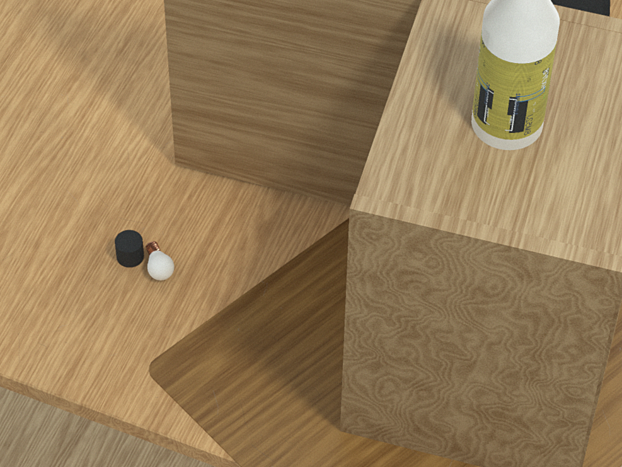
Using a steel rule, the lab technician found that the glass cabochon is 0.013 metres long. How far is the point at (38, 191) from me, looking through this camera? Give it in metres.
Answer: 2.3 metres
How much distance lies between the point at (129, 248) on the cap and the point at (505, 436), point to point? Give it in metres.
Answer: 0.5 metres
